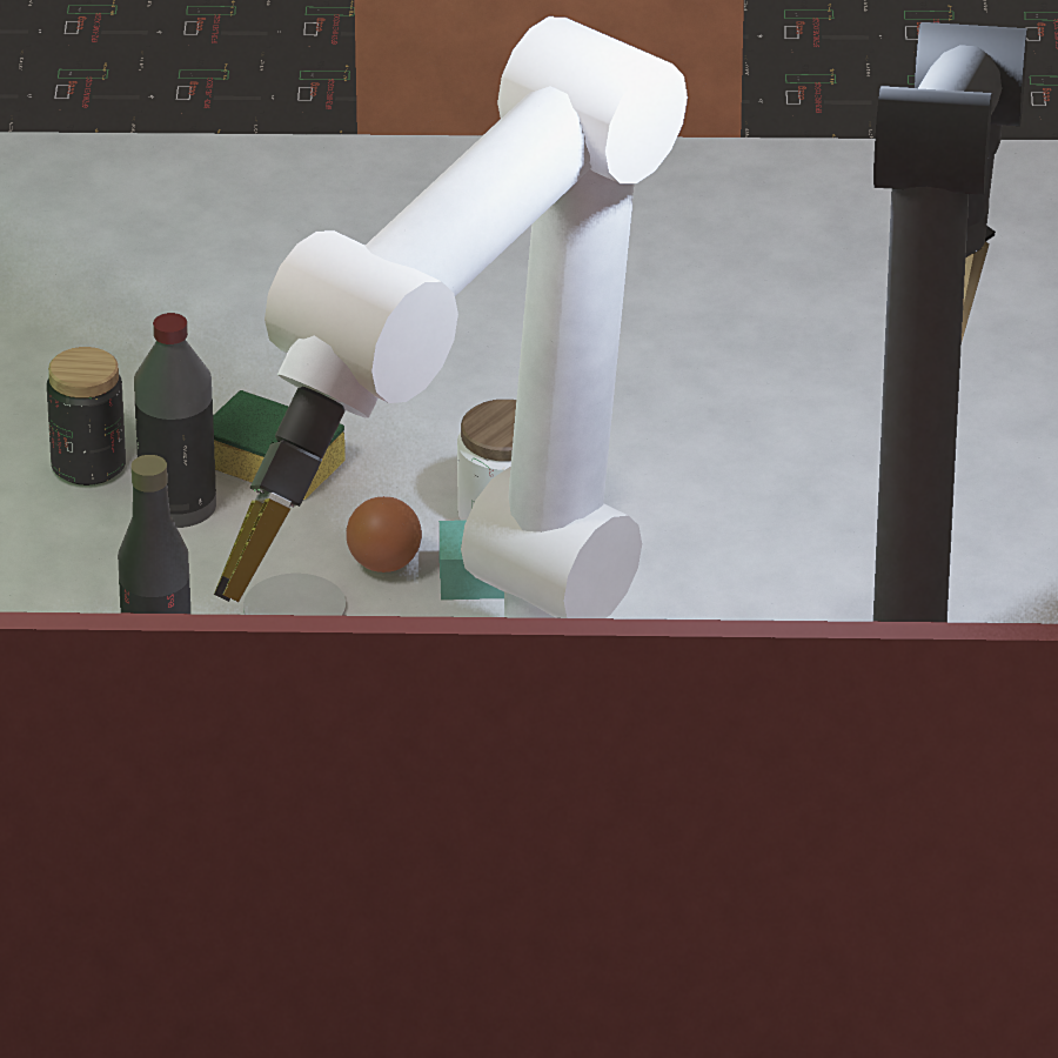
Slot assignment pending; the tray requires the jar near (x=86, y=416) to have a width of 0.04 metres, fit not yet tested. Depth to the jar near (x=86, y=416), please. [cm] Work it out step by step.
Actual size ≈ 6.7 cm
Opposite edges: (48, 418), (123, 413)
Apparent size = √((123 − 48)² + (418 − 413)²) = 75 px
Focal length ≈ 6280 px
Depth = focal length × actual size ÷ apparent size = 6280 × 6.7 ÷ 75 = 561.0 cm
